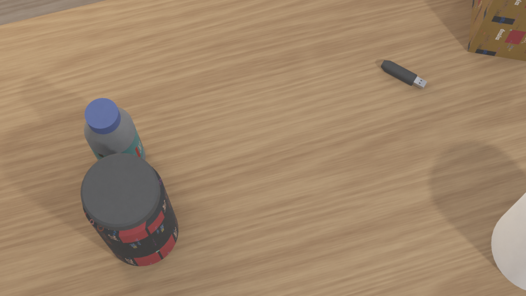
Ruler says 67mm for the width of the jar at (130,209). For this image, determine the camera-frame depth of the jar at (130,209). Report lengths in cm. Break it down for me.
True size = 6.7 cm (as stated)
Edge pixels: (92, 225), (167, 195)
Apparent size = sqrt((167 - 92)**2 + (225 - 195)**2) = 81 px
Focal length ~ 760 px
Distance = focal length * true size / apparent size = 760 * 6.7 / 81 = 62.9 cm
